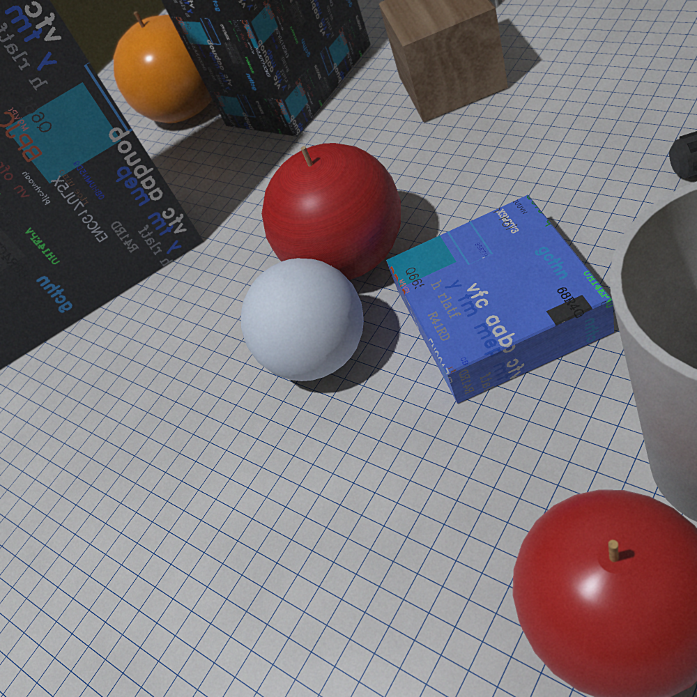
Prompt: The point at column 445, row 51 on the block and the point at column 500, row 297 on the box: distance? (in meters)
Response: Approx. 0.174 m

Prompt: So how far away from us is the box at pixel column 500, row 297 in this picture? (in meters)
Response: Approx. 0.325 m

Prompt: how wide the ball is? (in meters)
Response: Approx. 0.055 m

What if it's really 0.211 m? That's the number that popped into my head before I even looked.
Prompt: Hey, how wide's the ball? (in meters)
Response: Approx. 0.055 m

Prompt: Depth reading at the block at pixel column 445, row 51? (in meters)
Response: Approx. 0.42 m

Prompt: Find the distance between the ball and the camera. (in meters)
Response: Approx. 0.318 m

